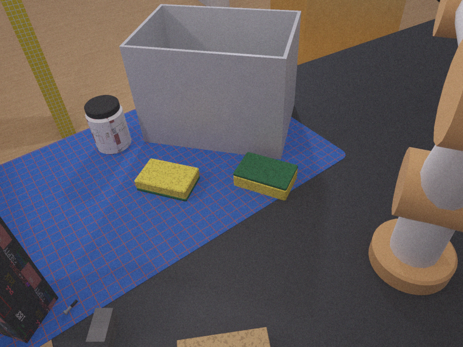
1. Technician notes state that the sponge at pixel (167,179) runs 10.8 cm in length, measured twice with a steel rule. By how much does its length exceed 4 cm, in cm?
6.8 cm
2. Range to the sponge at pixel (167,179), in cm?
72.4 cm
